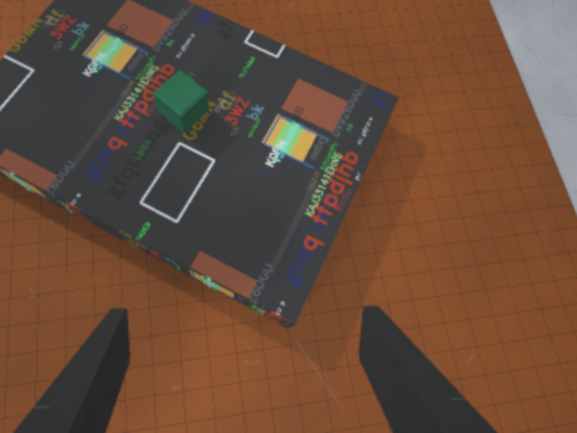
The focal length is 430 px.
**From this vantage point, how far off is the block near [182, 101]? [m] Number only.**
0.22

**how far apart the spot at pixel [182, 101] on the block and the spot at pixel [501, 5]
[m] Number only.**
0.268

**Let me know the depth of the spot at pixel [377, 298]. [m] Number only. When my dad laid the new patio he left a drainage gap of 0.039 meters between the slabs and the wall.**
0.252

